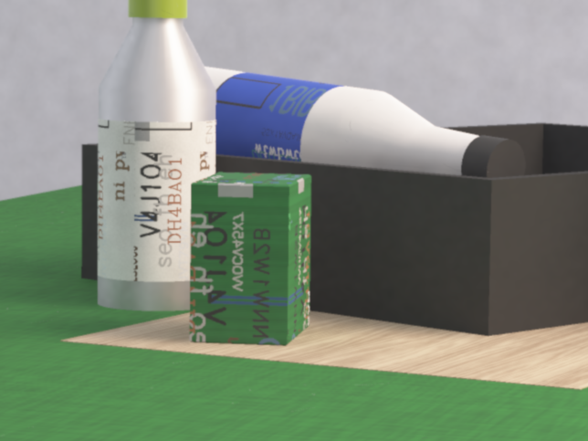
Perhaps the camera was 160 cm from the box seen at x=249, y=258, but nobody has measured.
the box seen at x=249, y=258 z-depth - 118 cm
